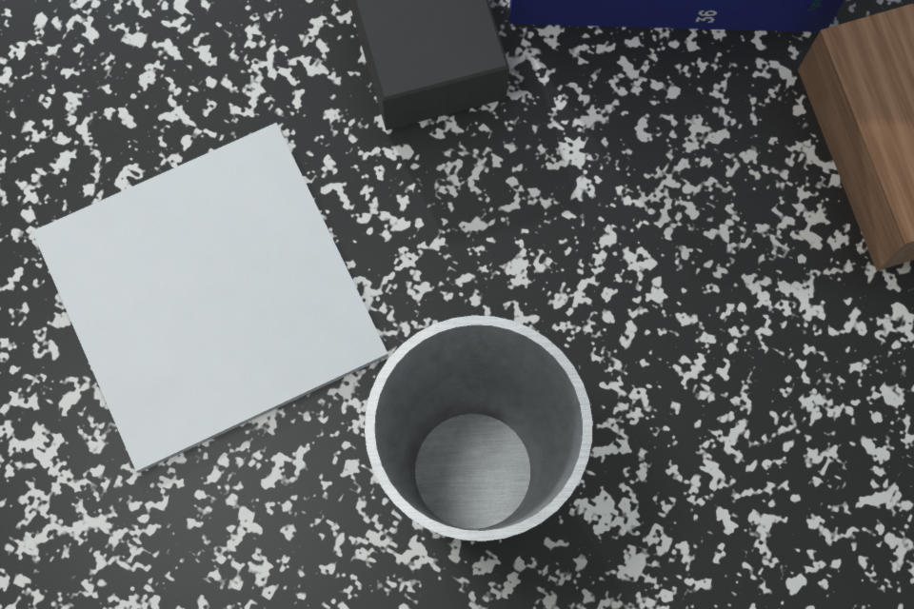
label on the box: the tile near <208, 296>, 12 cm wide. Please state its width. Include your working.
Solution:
True span = 12.0 cm, as given
Answer: 12.0 cm
